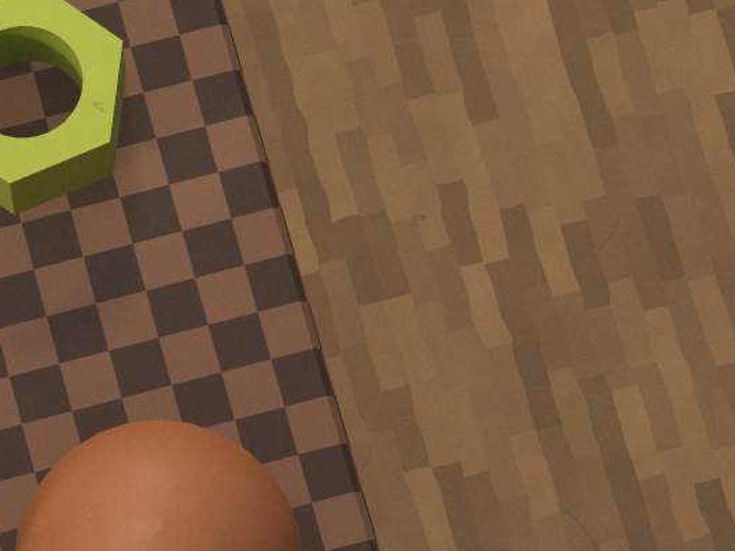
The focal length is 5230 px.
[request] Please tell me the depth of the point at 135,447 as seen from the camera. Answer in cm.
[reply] 101.5cm
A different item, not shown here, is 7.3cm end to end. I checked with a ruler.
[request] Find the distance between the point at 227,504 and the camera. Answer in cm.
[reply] 100.9cm
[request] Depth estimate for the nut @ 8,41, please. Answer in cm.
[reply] 108.1cm
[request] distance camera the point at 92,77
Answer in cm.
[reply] 107cm
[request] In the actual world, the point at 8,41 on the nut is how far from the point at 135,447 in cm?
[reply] 10.9cm
